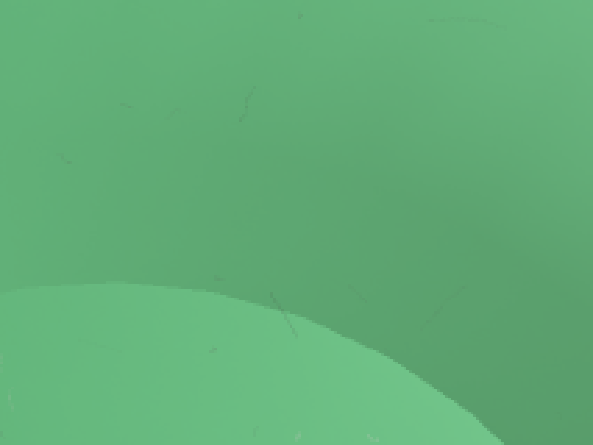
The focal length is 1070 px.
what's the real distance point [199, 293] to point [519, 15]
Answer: Approximately 5.8 cm.
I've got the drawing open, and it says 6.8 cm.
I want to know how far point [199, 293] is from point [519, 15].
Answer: That's given as 6.8 cm.
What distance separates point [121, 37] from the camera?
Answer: The camera is 17.9 cm from point [121, 37].
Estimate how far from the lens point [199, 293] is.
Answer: The depth is 17.9 cm.
